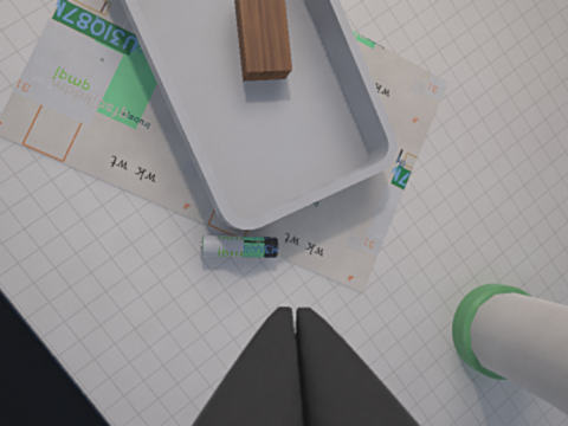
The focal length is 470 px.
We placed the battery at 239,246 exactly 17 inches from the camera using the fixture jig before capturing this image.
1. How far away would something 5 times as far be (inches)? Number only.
85
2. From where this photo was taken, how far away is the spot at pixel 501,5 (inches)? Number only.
20
